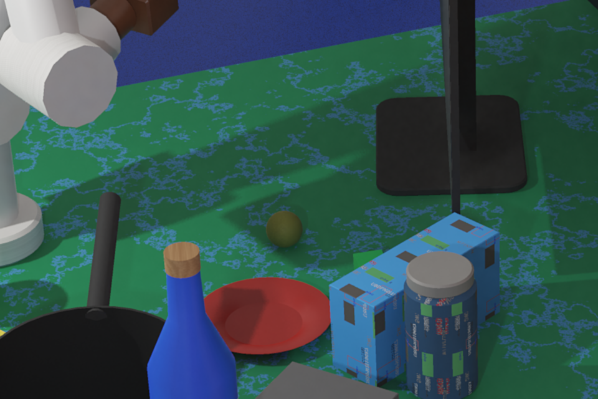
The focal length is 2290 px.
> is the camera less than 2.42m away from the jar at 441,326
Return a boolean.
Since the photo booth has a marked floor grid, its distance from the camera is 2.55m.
false
